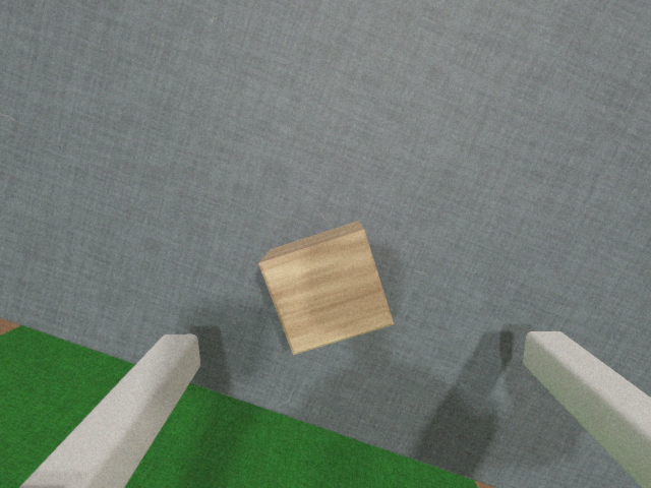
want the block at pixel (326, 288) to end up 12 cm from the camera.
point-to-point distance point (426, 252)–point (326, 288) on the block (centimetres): 4
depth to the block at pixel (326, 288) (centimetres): 11
